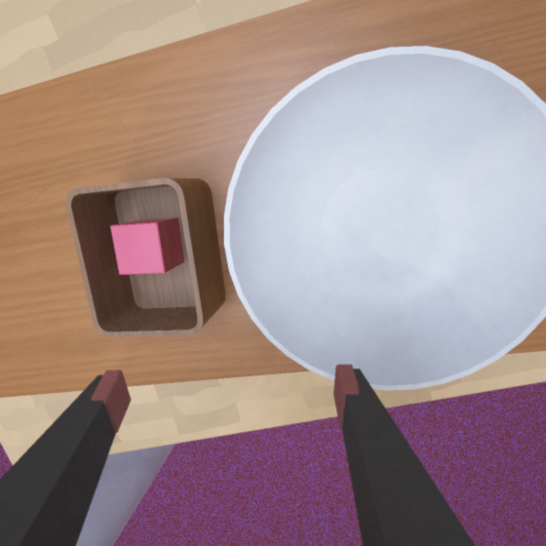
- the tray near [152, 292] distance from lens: 267 millimetres
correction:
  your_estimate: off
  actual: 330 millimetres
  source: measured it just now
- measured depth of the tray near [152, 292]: 330 millimetres
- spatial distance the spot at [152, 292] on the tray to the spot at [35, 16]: 243 millimetres
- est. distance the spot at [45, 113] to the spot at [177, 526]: 1729 millimetres
